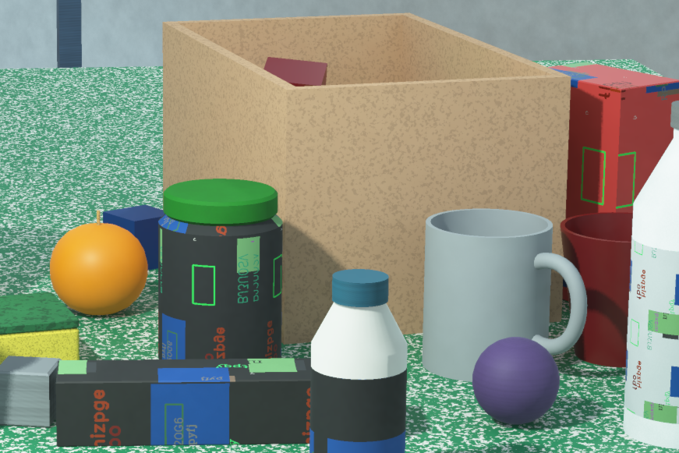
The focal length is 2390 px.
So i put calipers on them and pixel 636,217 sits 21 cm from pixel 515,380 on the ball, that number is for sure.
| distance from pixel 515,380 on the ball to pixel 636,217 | 21 cm. |
